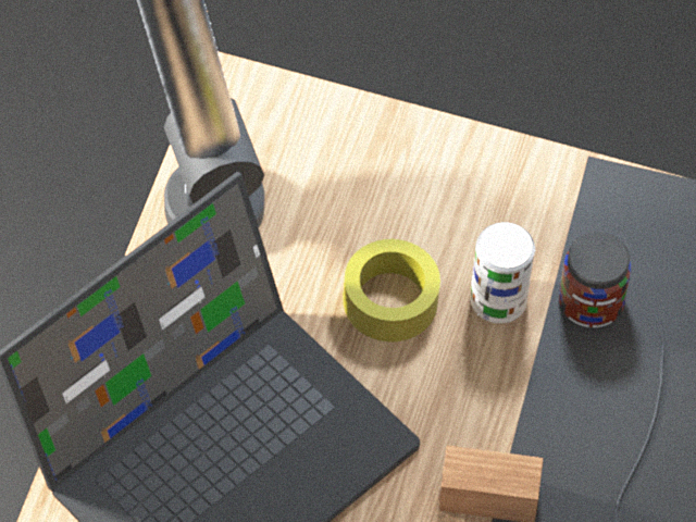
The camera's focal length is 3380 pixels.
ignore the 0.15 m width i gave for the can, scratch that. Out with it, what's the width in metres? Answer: Around 0.06 m.
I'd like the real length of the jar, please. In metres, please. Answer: Around 0.11 m.
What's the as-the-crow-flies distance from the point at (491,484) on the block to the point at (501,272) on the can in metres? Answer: Around 0.25 m.
